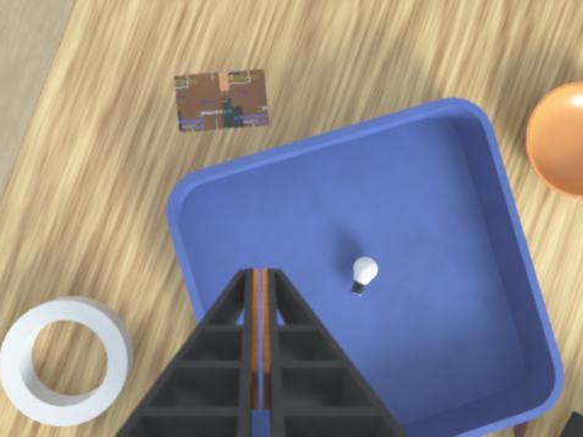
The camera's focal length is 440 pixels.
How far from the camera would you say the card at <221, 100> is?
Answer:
41.4 cm.
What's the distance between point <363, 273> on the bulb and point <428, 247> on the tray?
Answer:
7.6 cm.
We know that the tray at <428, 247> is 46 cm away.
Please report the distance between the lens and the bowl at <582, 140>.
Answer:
48.4 cm.
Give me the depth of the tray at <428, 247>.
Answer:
46 cm.
